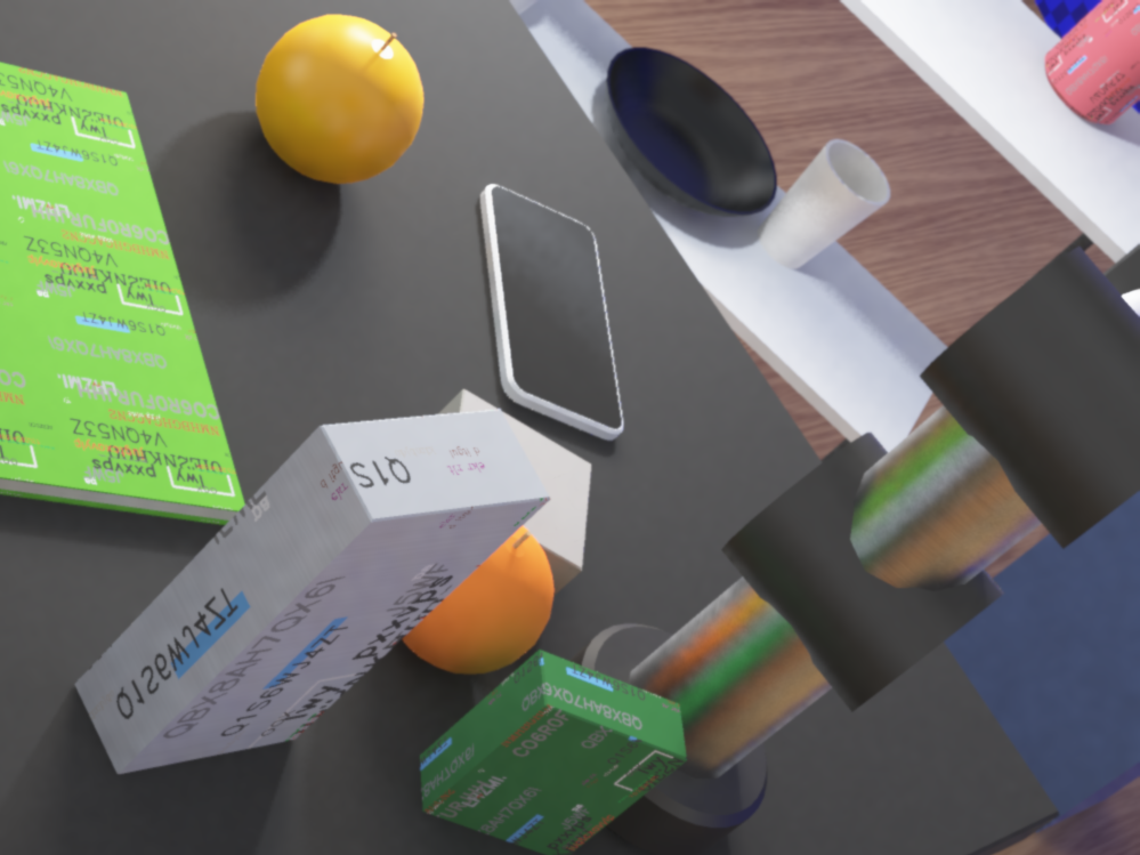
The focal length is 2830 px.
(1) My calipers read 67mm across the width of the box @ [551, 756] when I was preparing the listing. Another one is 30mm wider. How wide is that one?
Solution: 97mm
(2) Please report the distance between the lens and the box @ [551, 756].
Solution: 831mm
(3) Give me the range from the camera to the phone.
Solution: 1034mm
